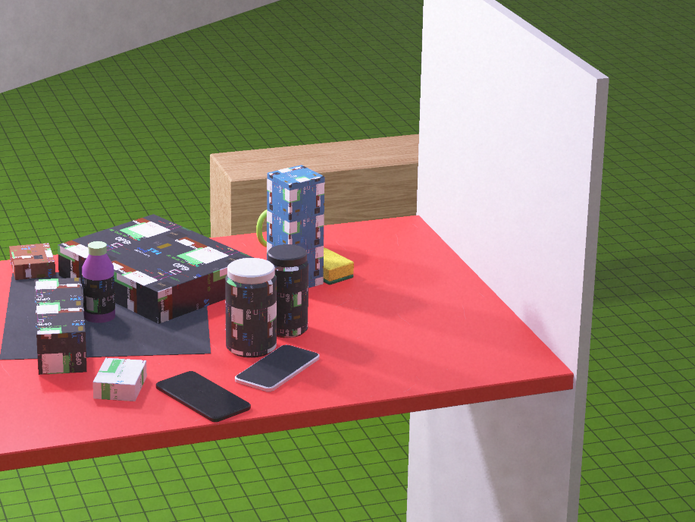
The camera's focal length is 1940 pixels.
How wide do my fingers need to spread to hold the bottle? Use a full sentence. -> The bottle measures 0.05 m across.
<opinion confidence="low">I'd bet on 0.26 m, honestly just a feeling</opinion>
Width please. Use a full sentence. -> Edge to edge, the bottle spans 0.05 m.
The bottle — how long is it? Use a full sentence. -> The overall length of the bottle works out to 0.14 m.
